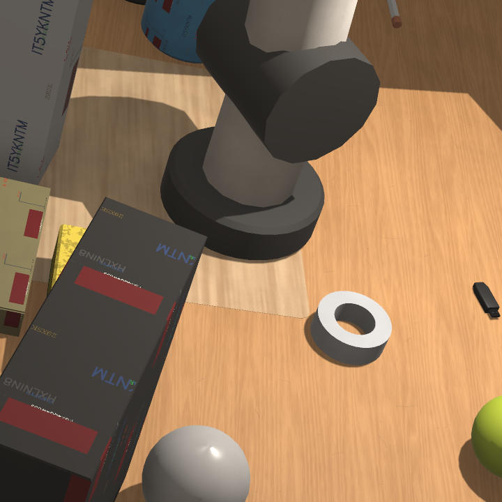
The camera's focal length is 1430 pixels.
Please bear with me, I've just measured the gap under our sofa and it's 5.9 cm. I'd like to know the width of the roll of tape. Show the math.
Distance from the camera ≈ 104.9 cm
Opposite edges: (316, 311), (385, 344)
Apparent size = √((385 - 316)² + (344 - 311)²) = 76 px
Physical size = distance from the camera · apparent size / focal length = 104.9 · 76 / 1430 = 5.6 cm
